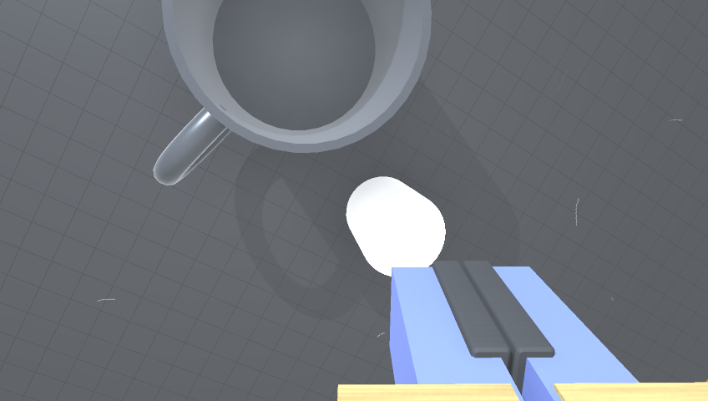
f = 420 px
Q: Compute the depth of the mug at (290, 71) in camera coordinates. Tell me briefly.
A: Depth: 20.1 centimetres.
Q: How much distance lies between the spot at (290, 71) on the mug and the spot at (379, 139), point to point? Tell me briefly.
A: About 5.6 centimetres, straight-line.
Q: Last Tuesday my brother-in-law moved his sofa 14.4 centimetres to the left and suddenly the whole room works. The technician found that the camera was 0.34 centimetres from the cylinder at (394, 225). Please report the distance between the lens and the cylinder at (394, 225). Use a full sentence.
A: It looks closer to 18.5 centimetres, so I'd double-check that 0.34 centimetres.
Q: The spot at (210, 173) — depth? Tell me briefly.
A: It's roughly 21 centimetres from the lens.
